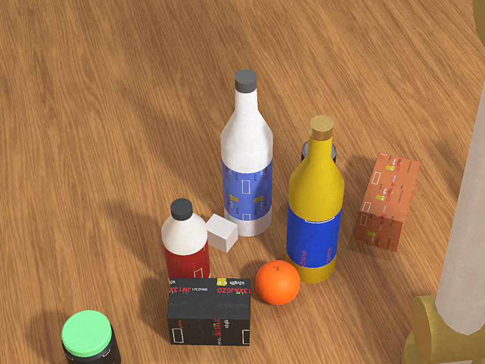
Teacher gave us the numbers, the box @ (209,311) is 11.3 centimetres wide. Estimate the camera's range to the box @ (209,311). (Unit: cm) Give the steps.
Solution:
True span = 11.3 cm (from the question)
Edge pixels: (167, 311), (250, 312)
Apparent span = √((250 − 167)² + (312 − 311)²) = 83 px
Focal length ≈ 780 px
Distance from the camera = focal length × true span ÷ apparent span = 780 × 11.3 ÷ 83 = 106.2 cm
